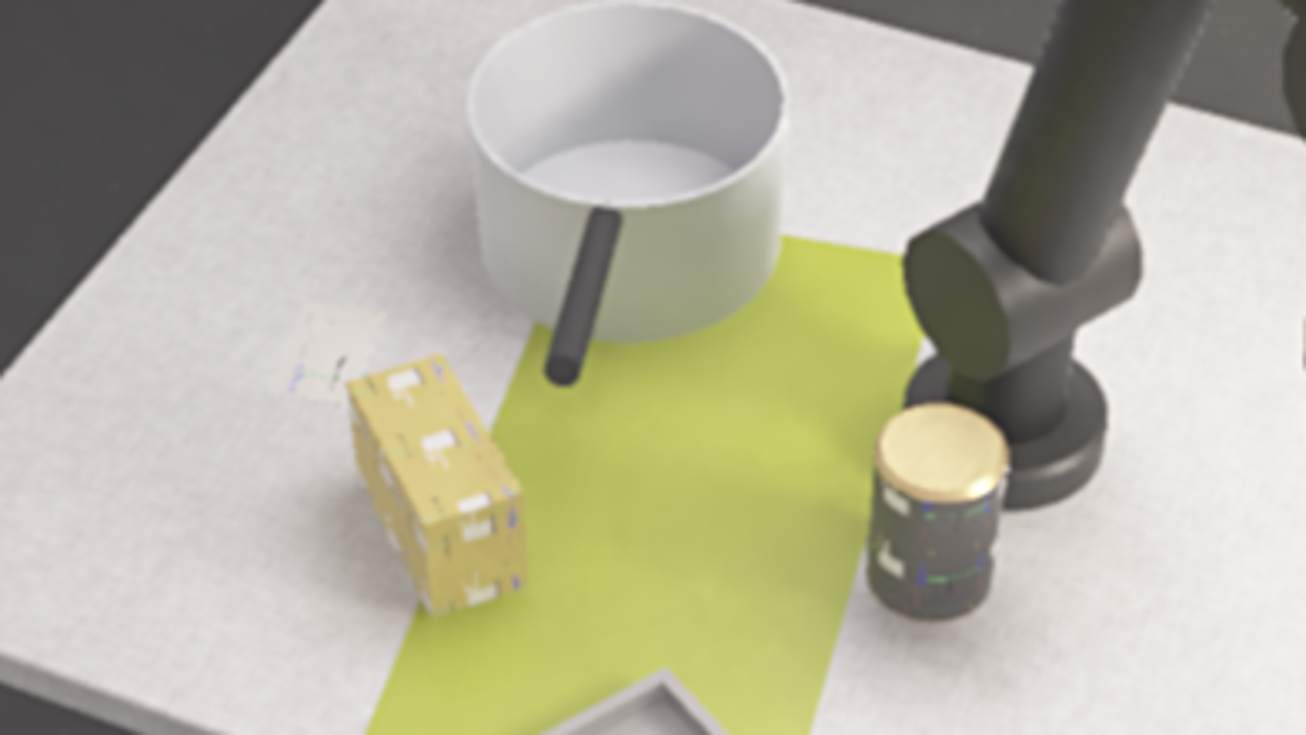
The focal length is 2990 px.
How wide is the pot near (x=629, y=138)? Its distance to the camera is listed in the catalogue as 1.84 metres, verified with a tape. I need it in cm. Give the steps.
Depth = 184.0 cm (given)
Edge pixels: (480, 205), (783, 174)
Span in the image = √((783 - 480)² + (205 - 174)²) = 305 px
Real span = depth × span in the image / focal length = 184.0 × 305 / 2990 = 18.8 cm
